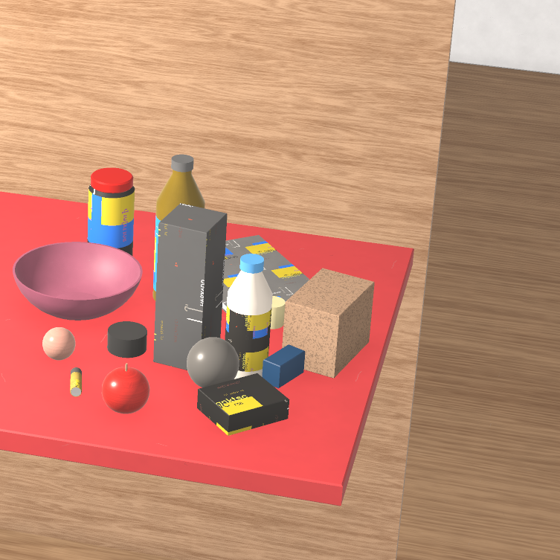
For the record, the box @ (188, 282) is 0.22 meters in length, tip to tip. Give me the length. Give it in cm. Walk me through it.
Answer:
Actual size ≈ 22.0 cm (given)
Answer: 22.0 cm
